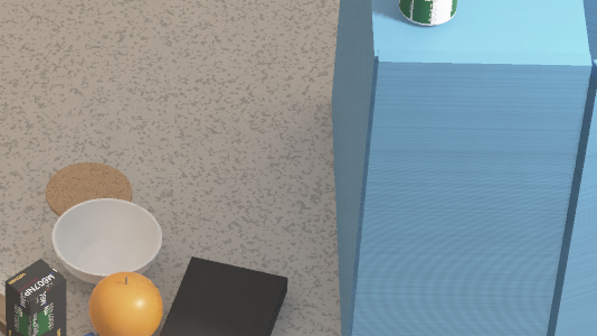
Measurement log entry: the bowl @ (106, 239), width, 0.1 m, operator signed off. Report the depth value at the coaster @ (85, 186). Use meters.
approx. 2.9 m
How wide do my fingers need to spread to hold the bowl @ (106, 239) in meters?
0.1 m
